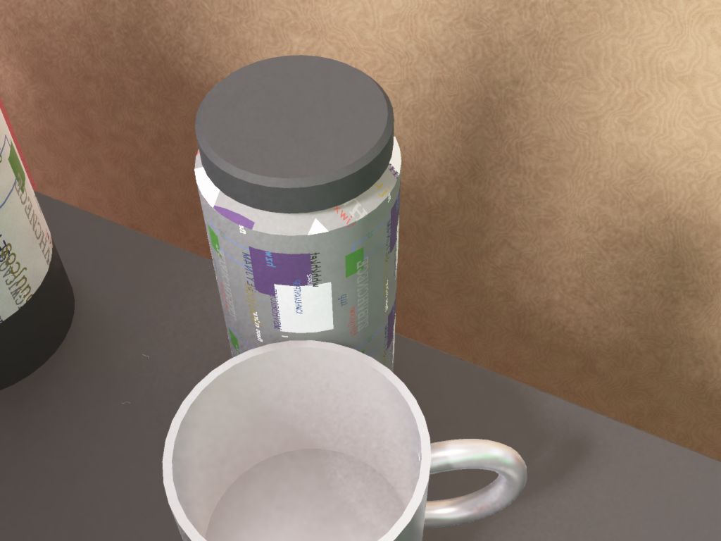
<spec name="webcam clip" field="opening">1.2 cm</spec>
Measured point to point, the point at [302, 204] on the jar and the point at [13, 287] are 15.9 cm apart.
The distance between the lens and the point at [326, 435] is 36.6 cm.
